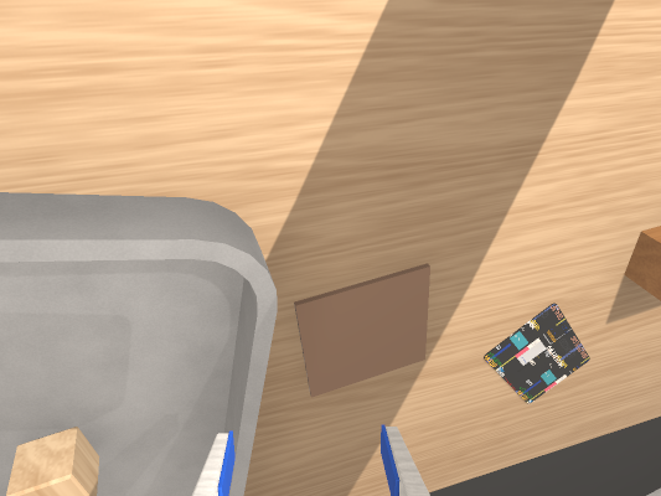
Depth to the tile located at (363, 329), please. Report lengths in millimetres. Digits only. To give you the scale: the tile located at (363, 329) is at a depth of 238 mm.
238
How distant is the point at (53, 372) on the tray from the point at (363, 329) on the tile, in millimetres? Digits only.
140
